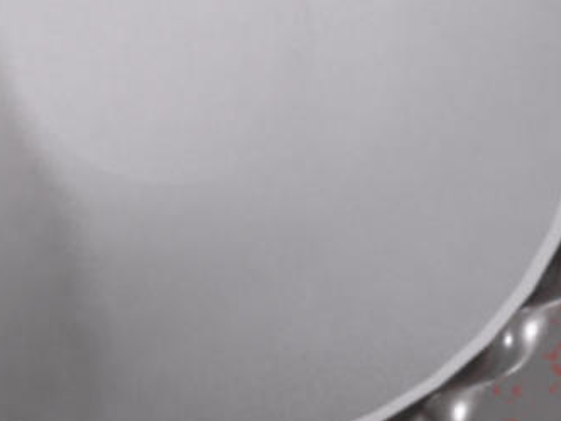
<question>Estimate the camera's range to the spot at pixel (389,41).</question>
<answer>235 millimeters</answer>
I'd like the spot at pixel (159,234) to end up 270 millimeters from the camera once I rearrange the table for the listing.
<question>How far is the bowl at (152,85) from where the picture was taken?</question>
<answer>246 millimeters</answer>
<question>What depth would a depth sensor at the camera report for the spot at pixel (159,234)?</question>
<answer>263 millimeters</answer>
